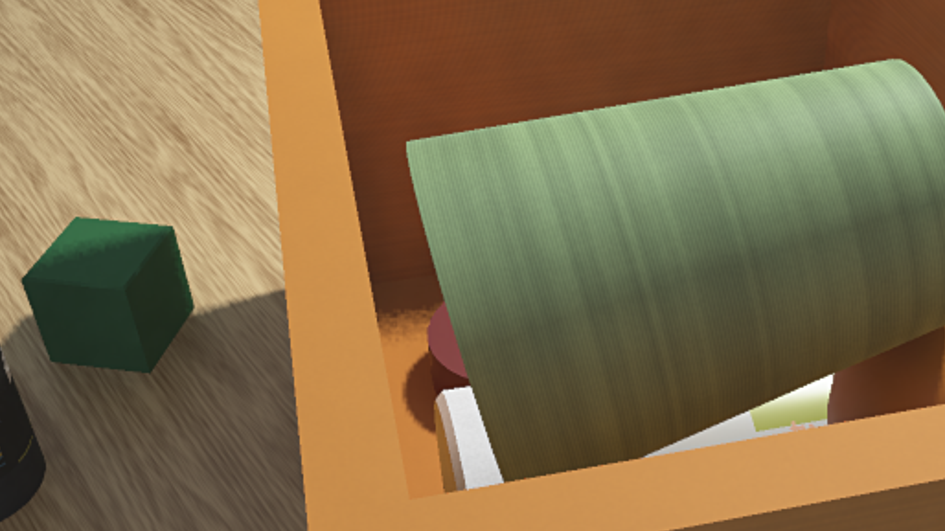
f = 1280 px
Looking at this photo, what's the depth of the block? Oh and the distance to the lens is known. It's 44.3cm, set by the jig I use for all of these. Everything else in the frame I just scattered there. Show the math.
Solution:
Depth = 44.3 cm (given)
So the depth is 44.3 cm.
